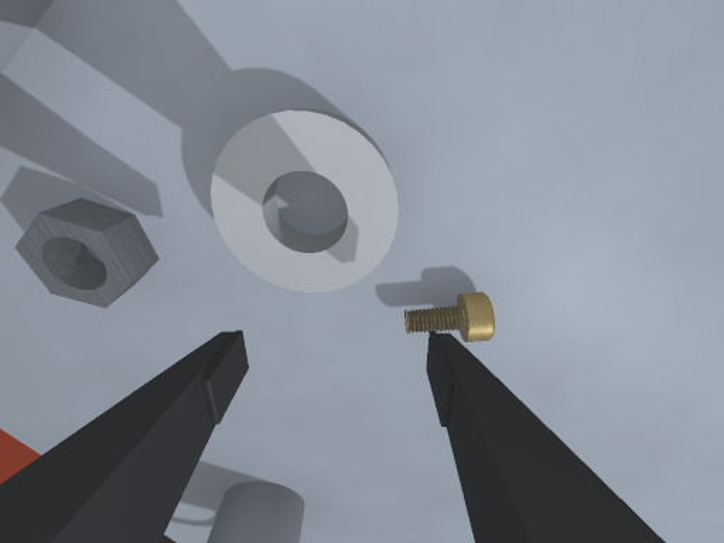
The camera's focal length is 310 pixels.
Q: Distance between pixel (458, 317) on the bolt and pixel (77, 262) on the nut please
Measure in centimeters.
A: ~17.5cm.
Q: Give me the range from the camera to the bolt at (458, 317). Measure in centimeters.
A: ~14.4cm.
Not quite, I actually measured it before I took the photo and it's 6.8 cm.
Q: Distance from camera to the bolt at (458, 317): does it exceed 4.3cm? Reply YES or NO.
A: YES.
